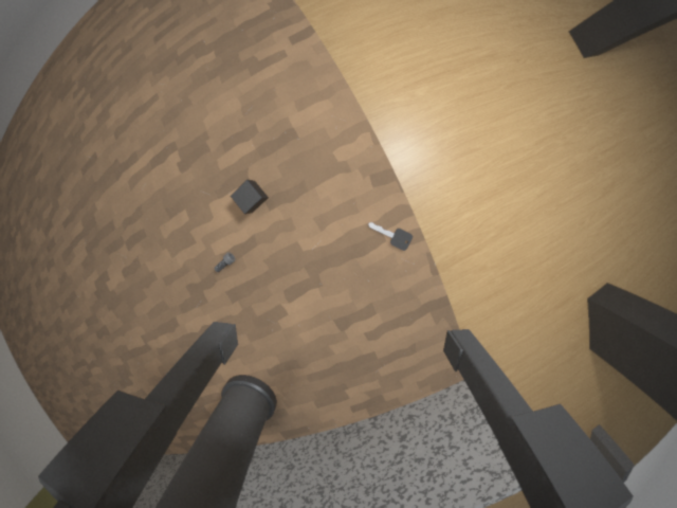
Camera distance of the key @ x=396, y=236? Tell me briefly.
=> It's roughly 335 millimeters from the lens.
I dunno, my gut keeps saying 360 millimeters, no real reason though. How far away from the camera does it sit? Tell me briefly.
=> It's 335 millimeters away.
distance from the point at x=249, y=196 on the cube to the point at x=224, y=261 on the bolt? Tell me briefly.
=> Around 95 millimeters.
